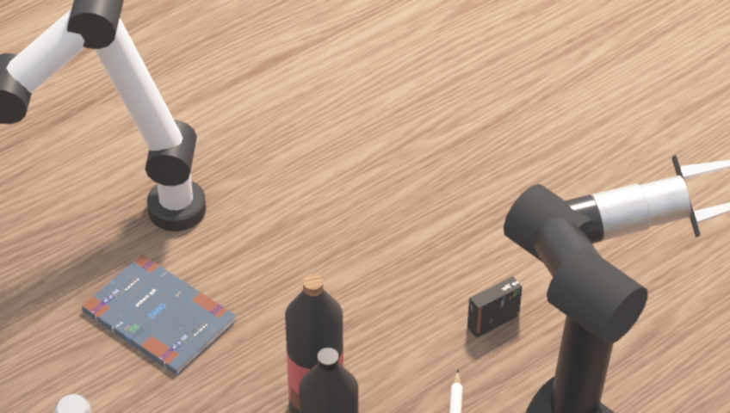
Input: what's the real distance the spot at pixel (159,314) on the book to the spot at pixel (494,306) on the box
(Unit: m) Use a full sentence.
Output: Going straight from the spot at pixel (159,314) on the book to the spot at pixel (494,306) on the box covers 0.55 m.
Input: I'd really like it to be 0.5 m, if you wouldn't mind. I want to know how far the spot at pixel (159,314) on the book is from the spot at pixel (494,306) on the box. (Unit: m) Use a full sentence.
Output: The distance from the spot at pixel (159,314) on the book to the spot at pixel (494,306) on the box is 0.55 m.
